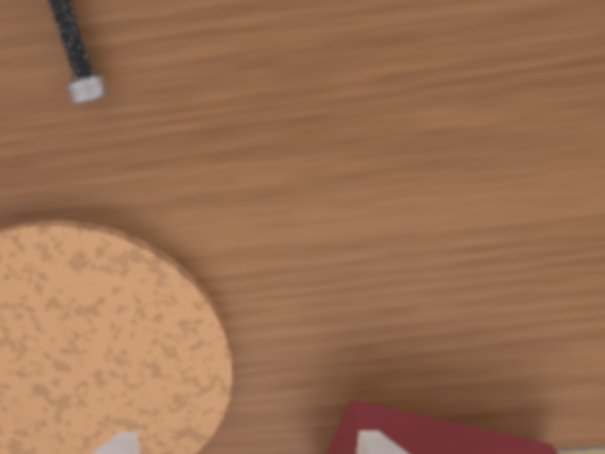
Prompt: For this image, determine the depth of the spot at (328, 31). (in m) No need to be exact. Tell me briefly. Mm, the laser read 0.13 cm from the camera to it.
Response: 0.13 cm can't be right. It looks like about 0.13 m.

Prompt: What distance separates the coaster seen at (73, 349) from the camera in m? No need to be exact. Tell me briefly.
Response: 0.15 m or so.

